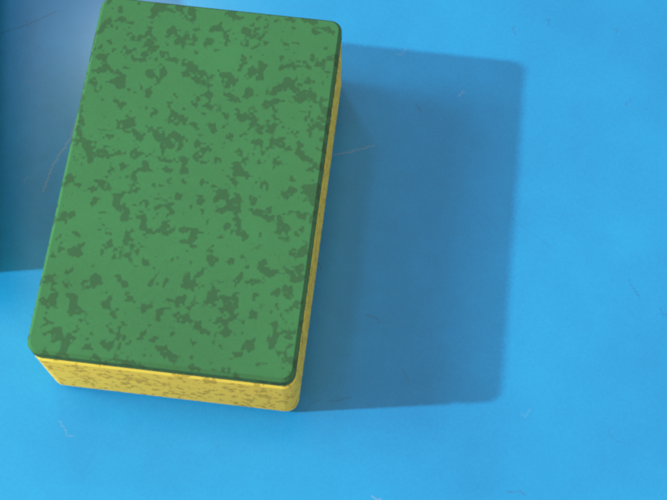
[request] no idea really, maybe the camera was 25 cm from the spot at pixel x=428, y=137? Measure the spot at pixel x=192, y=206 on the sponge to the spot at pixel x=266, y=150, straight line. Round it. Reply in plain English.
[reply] Estimated: 3 cm.
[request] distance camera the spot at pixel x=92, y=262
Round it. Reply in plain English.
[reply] Its depth is about 34 cm.
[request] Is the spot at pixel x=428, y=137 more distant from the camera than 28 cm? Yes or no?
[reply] Yes.
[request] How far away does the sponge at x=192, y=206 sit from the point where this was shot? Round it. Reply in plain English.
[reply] The depth is 34 cm.
